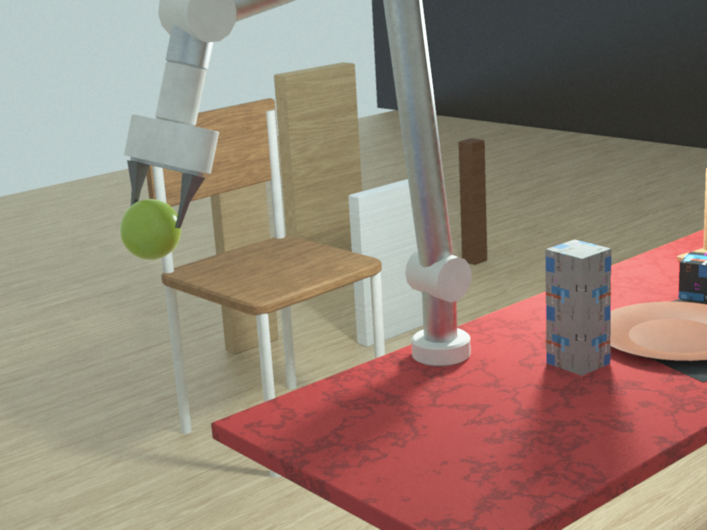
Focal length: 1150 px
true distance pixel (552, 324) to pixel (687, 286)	1.3 ft
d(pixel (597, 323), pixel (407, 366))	1 ft
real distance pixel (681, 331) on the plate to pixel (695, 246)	1.7 ft
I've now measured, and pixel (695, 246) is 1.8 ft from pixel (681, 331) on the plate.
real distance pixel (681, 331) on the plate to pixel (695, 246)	1.8 ft
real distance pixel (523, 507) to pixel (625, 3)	18.3 ft
